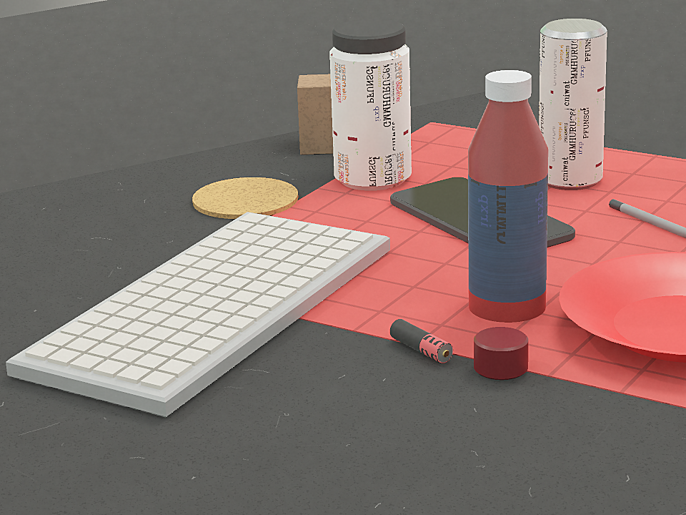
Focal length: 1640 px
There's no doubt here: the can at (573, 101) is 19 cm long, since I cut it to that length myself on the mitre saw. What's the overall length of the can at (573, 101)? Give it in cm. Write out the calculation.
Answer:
Real size = 19.0 cm, as given
There's nothing to calculate: the length is 19.0 cm.
